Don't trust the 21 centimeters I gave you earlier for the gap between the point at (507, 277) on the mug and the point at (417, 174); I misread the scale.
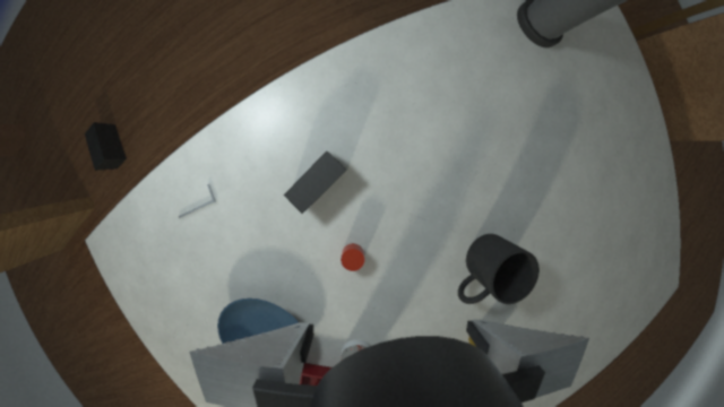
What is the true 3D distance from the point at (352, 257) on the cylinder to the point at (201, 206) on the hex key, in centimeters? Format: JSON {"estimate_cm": 24}
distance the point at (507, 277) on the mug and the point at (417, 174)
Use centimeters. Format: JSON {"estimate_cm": 20}
